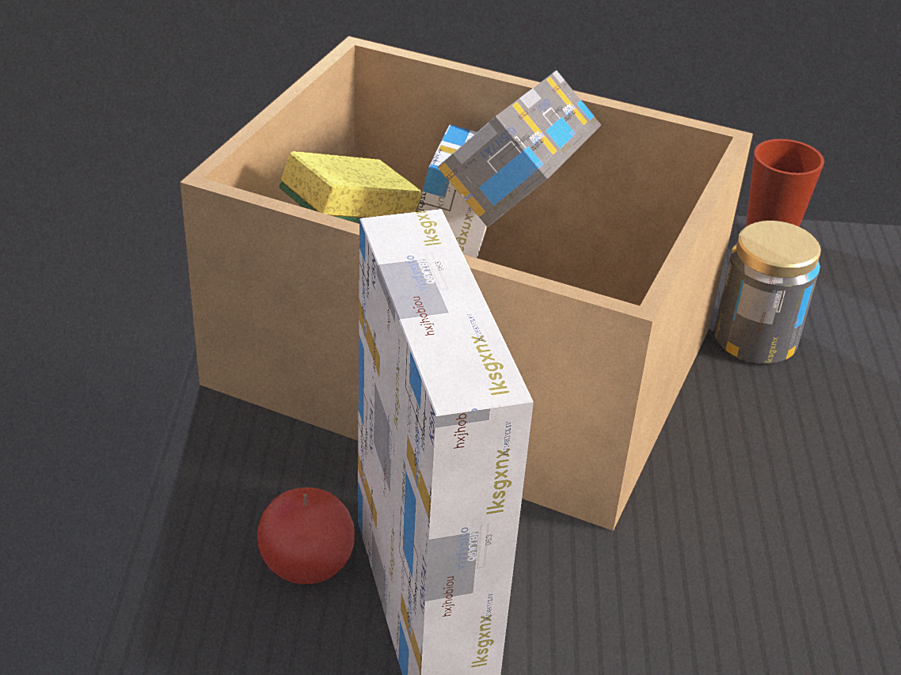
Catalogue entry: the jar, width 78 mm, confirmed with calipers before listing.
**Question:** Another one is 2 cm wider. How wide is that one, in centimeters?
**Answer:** 9.8 cm

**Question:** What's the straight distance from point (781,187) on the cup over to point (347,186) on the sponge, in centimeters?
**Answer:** roughly 49.2 cm

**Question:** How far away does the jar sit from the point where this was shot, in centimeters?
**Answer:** roughly 118.5 cm

